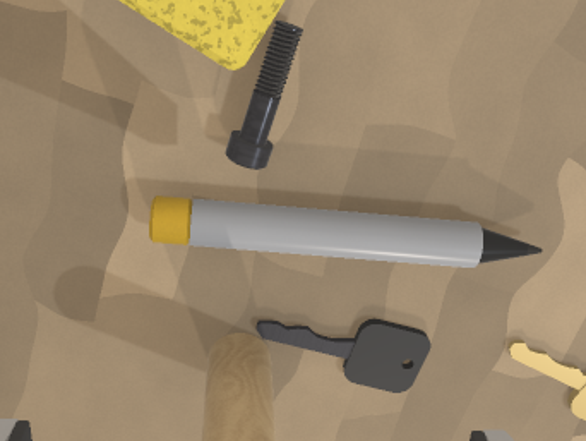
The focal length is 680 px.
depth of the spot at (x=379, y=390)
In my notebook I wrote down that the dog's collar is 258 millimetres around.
235 millimetres

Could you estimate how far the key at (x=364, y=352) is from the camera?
224 millimetres

